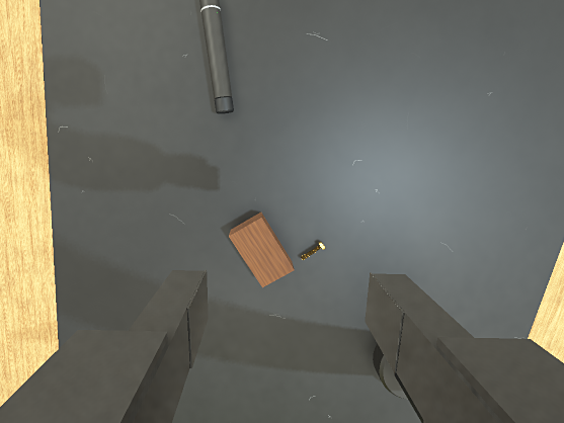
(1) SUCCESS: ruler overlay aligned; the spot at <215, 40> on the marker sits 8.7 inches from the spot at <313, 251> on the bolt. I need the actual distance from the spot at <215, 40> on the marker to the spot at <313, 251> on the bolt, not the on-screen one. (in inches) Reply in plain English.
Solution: 8.7 inches
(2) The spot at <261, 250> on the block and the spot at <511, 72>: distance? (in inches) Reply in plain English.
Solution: Straight line: 11.6 inches.
